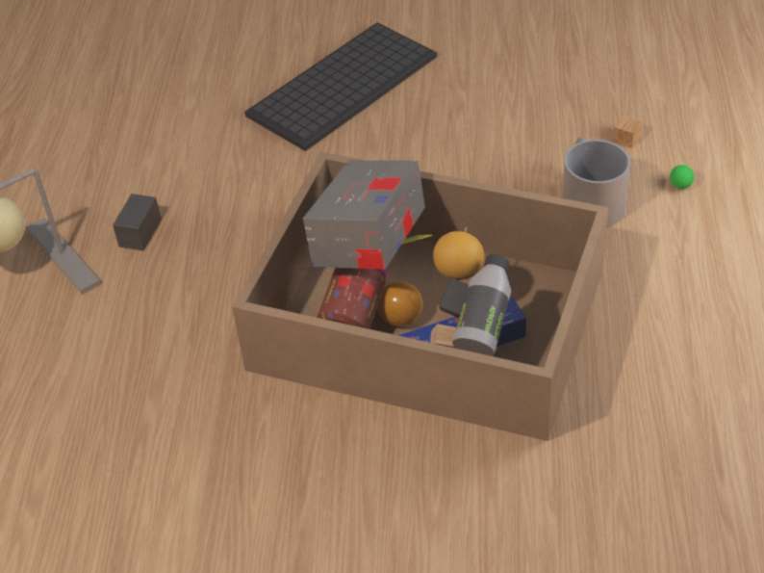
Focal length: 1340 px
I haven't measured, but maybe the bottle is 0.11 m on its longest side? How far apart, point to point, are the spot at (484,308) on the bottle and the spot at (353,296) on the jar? Around 0.18 m.
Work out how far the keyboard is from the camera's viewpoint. Maybe 2.08 m.
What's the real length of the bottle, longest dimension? Roughly 0.13 m at its longest.
